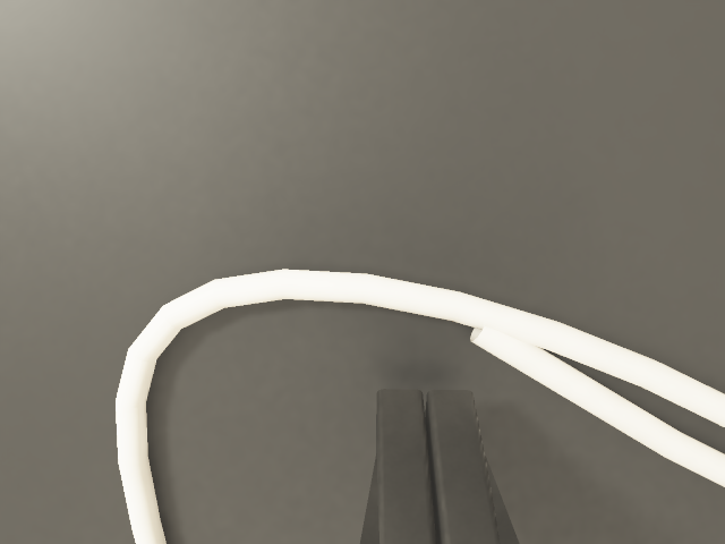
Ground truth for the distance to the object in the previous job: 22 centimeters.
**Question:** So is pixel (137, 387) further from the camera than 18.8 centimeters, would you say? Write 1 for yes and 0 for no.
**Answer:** 0

